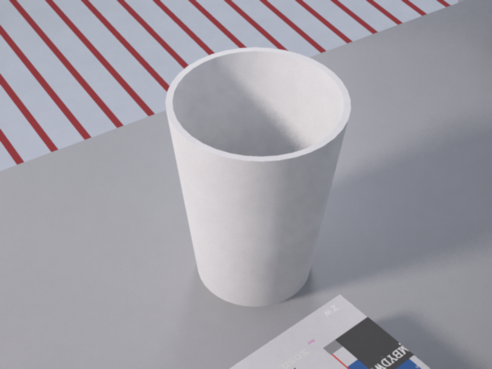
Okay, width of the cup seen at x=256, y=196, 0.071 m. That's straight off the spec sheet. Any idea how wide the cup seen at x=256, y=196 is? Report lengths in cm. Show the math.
Actual span = 7.1 cm (from the question)
There's nothing to calculate: the width is 7.1 cm.
